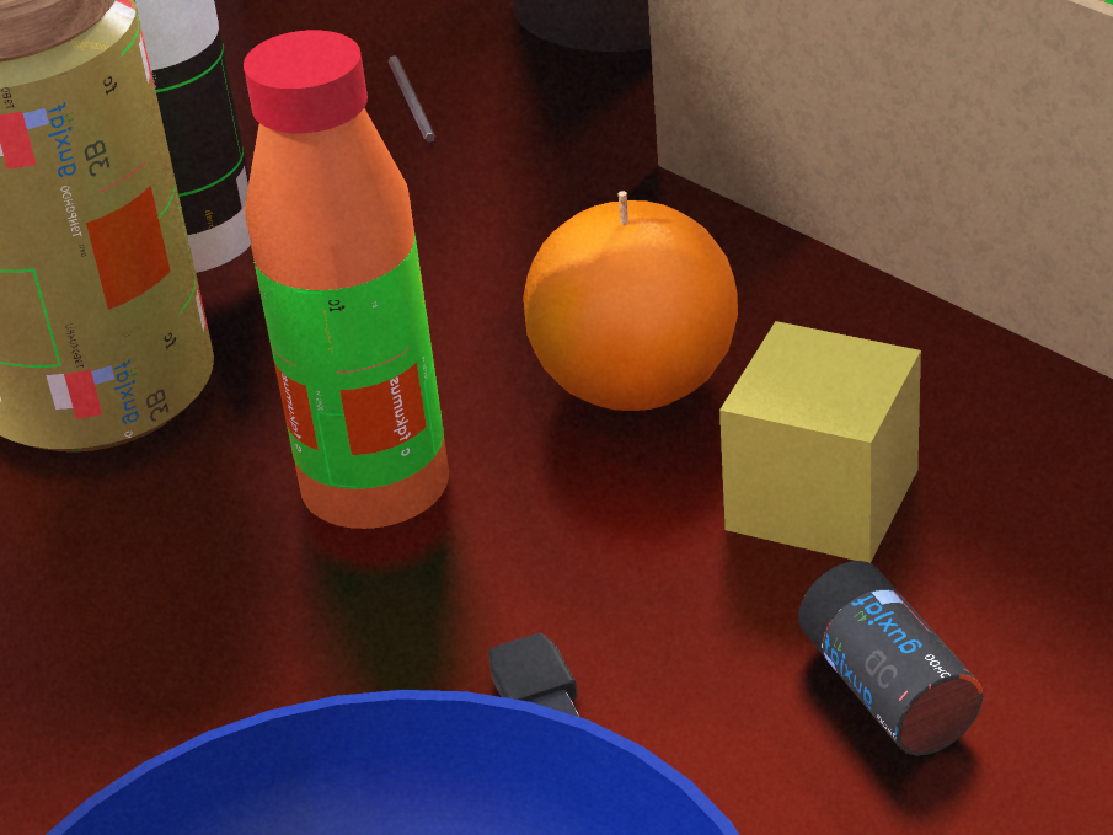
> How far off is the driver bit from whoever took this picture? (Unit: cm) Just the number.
84.2
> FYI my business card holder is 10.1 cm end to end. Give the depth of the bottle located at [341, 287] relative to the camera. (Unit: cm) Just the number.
61
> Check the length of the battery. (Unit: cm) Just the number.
5.5
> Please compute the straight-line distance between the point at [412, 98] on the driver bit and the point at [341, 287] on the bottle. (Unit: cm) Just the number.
24.9
